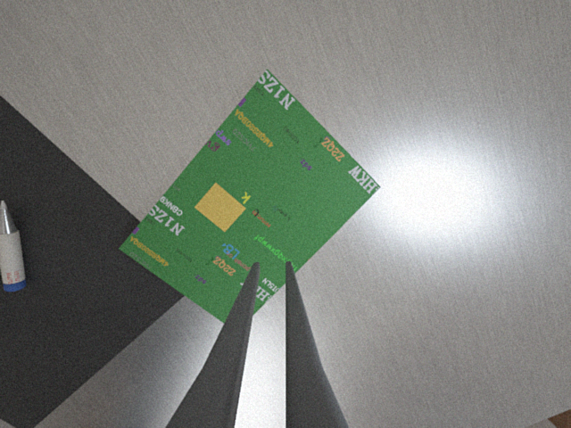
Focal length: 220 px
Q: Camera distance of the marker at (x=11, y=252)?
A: It's roughly 208 mm from the lens.
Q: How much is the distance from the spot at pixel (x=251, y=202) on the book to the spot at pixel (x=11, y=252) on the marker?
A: roughly 227 mm
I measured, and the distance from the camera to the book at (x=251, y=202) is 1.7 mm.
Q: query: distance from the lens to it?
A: It looks closer to 210 mm, so I'd double-check that 1.7 mm.
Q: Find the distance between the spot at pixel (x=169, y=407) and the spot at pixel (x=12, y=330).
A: About 188 mm.
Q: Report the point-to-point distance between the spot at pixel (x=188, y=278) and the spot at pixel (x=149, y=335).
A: ~92 mm
